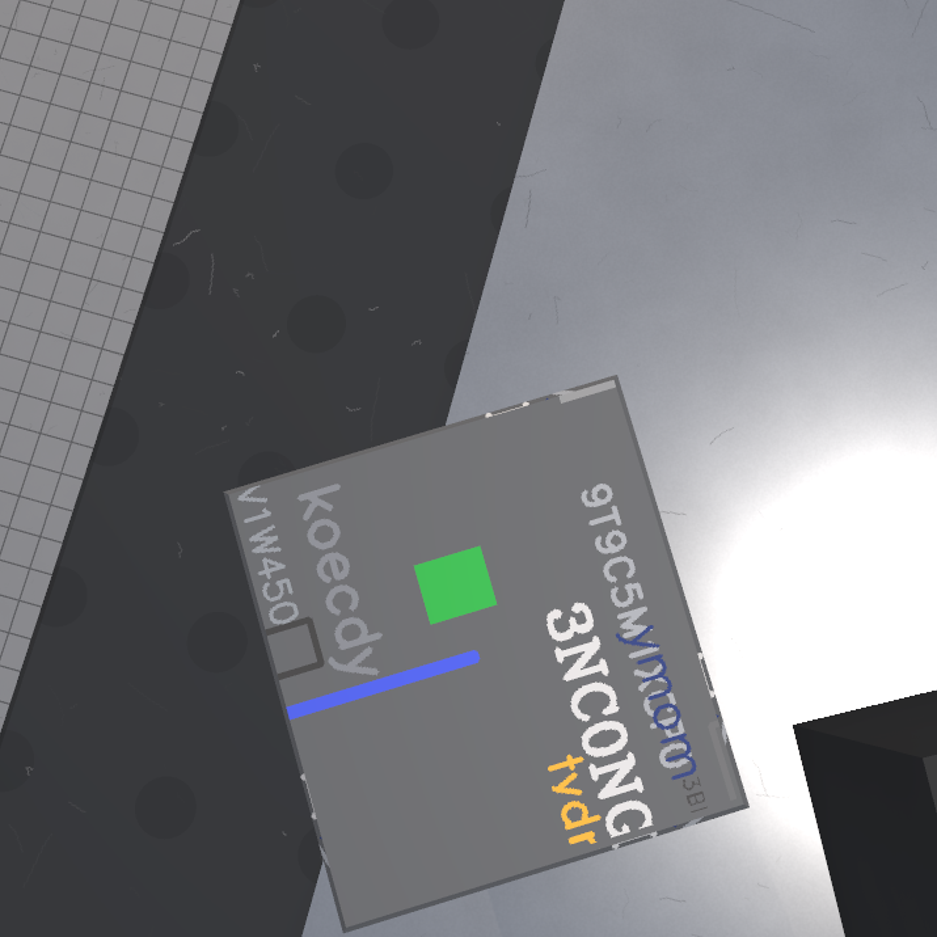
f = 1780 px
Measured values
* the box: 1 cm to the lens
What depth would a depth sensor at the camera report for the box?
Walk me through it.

1 cm can't be right, so I'll go by the picture.
True size ≈ 6.5 cm
Edges: (283, 712), (683, 592)
Apparent size = √((683 − 283)² + (712 − 592)²) = 418 px
Distance = focal length × true size / apparent size = 1780 × 6.5 / 418 = 27.7 cm
